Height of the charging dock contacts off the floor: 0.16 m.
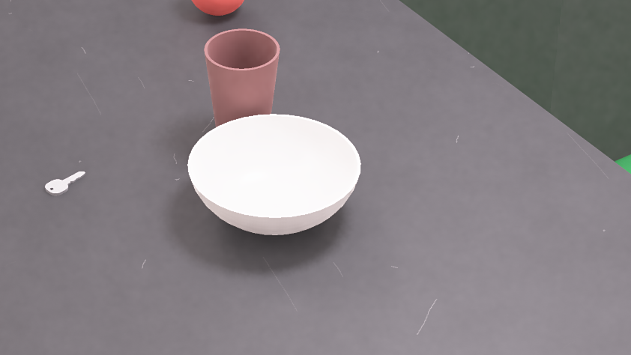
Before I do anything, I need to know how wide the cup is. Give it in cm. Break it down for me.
Depth: about 201.0 cm
Endpoints: (209, 80), (276, 70)
Span in the image = sqrt((276 - 209)^2 + (80 - 70)^2) = 68 px
Focal length: about 1930 px
Real span = depth * span in the image / focal length = 201.0 * 68 / 1930 = 7.1 cm
